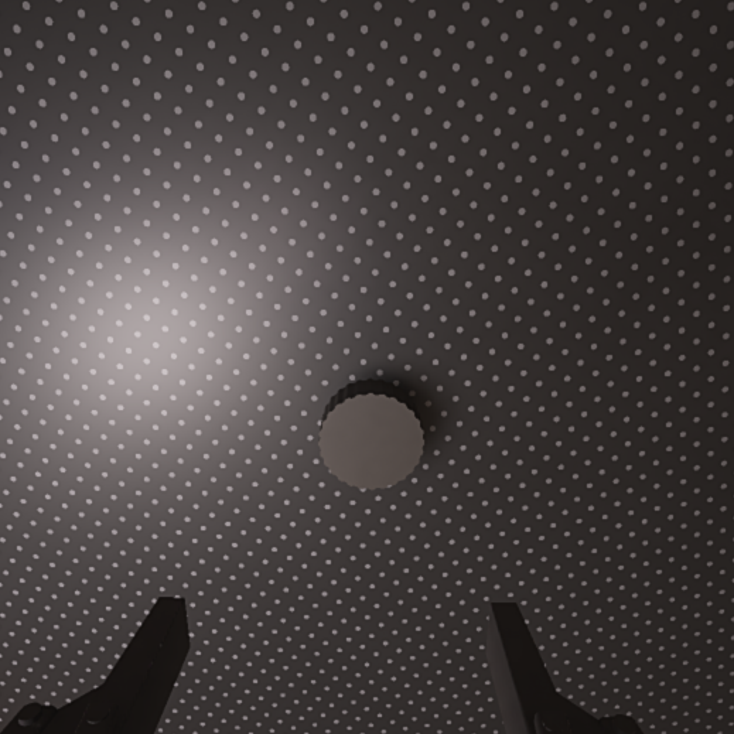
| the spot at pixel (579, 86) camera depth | 25.2 cm. |
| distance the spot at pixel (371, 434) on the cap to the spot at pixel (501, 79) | 17.7 cm. |
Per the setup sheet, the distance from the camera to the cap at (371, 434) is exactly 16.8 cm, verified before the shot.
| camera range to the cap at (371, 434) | 16.8 cm. |
